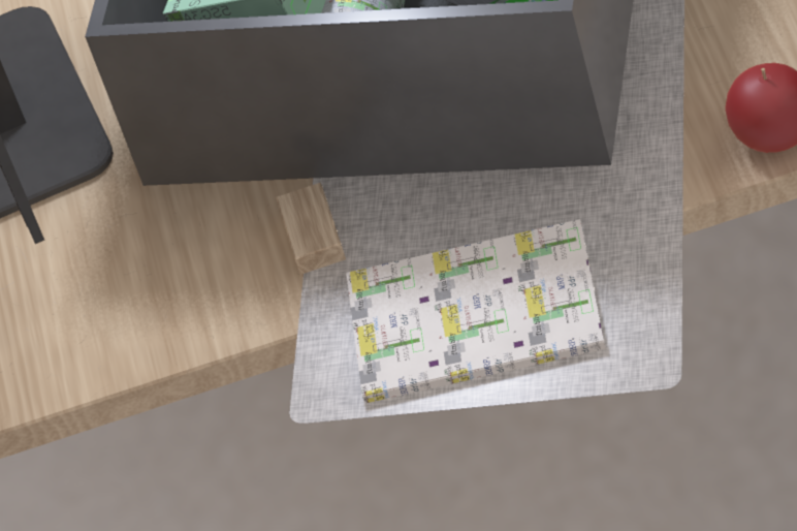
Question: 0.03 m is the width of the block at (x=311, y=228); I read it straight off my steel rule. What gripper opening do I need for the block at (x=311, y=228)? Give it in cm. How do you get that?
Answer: Actual size = 3.0 cm (your figure)
There's nothing to calculate: the width is 3.0 cm.
